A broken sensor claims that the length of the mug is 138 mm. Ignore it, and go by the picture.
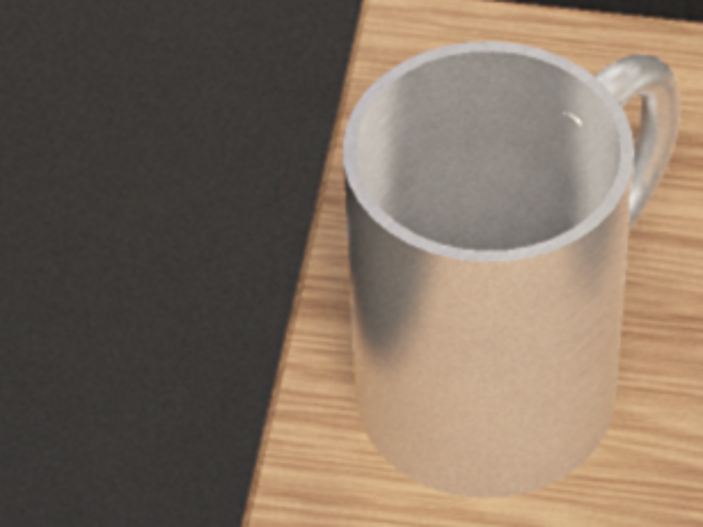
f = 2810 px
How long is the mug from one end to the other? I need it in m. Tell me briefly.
Looks like 0.112 m.
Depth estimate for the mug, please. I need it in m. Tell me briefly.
Close to 0.64 m.
